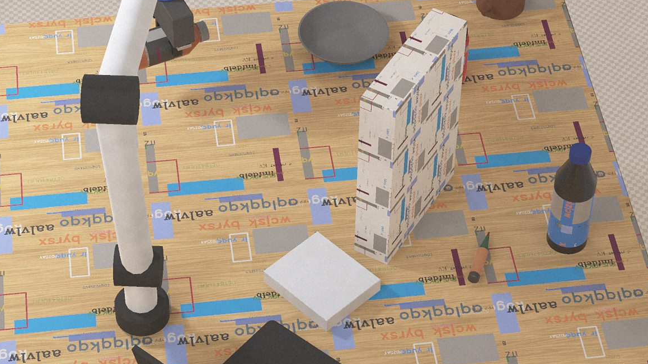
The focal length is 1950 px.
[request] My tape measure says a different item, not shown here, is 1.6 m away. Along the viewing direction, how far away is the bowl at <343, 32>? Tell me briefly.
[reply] Roughly 3.08 m.
